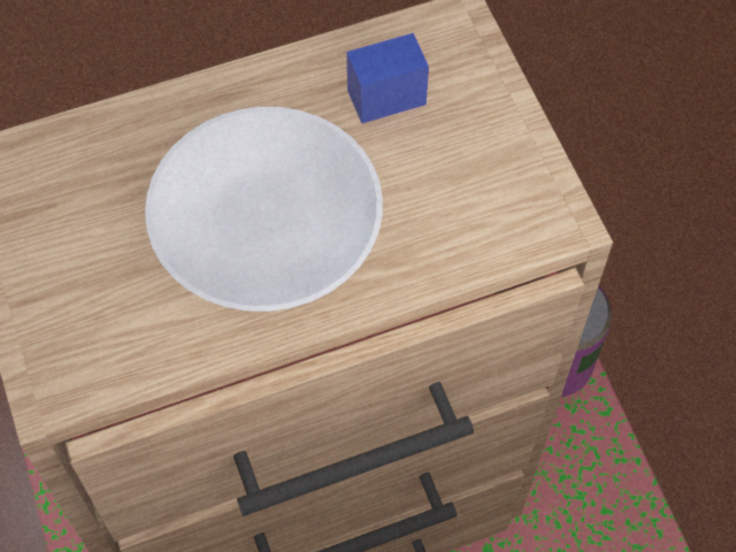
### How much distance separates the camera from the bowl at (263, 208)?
about 29.2 in

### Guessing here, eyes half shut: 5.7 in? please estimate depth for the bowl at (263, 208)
about 29.2 in

